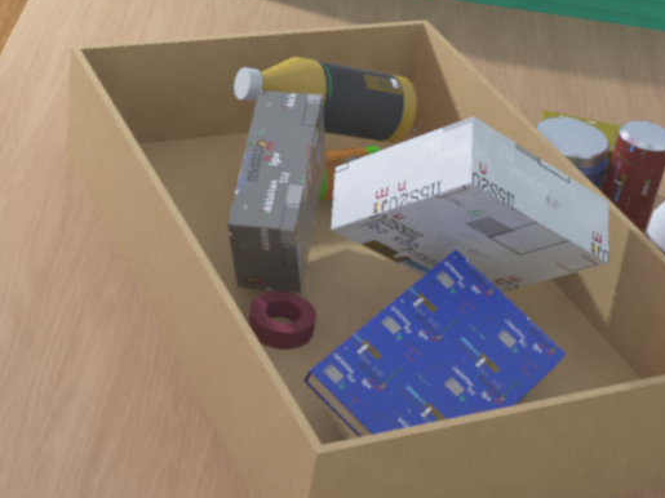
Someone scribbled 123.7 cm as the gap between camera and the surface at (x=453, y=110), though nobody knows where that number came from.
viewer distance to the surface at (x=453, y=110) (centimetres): 153
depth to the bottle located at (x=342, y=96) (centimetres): 137.5
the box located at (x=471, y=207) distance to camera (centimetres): 117
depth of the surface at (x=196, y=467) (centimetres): 112.1
